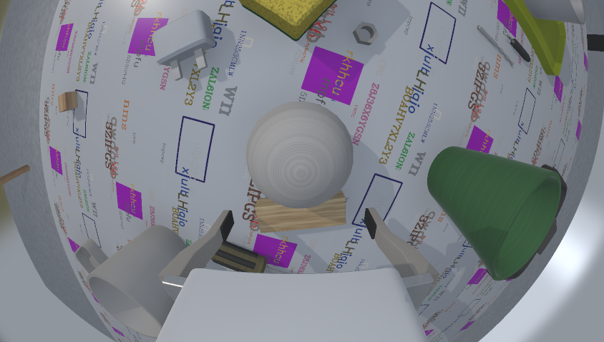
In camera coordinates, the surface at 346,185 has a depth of 7 inches.
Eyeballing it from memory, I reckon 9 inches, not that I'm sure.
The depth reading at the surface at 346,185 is 7 inches.
